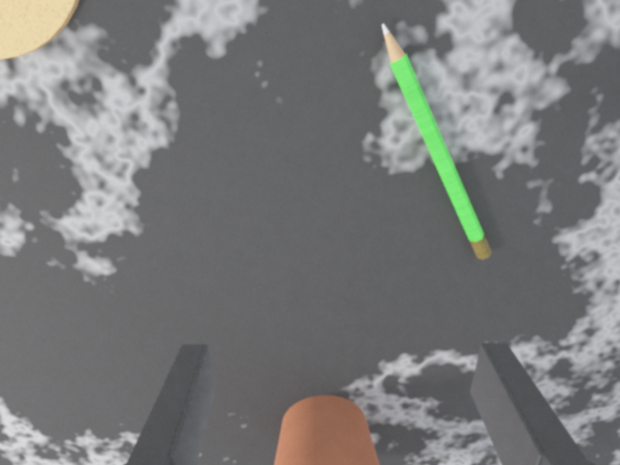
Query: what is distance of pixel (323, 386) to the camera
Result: 11.7 inches
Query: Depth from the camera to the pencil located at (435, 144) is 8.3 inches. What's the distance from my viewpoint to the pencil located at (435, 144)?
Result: 8.3 inches
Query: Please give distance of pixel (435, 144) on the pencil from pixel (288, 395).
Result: 7.8 inches
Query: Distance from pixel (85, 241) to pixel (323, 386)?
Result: 7 inches
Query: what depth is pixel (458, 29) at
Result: 7.6 inches
